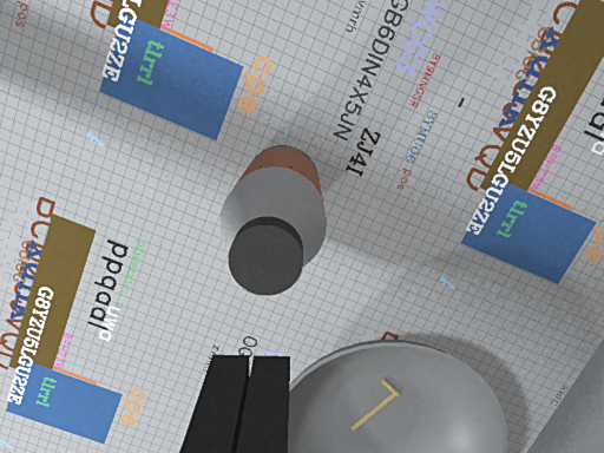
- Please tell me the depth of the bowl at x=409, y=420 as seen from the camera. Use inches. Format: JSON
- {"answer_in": 15.8}
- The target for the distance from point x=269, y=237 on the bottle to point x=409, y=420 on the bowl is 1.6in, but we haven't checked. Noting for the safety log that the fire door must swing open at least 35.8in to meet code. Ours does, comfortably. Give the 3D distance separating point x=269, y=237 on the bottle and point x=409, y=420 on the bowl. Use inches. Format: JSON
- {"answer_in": 11.4}
